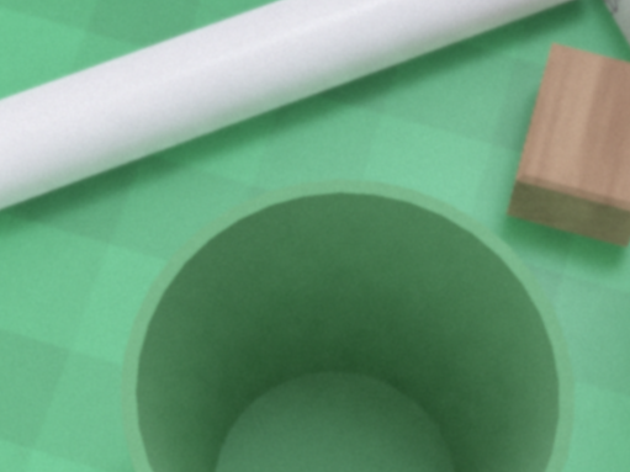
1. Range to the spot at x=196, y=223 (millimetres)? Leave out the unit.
478
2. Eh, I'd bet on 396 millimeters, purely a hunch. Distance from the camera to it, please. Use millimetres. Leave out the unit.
478
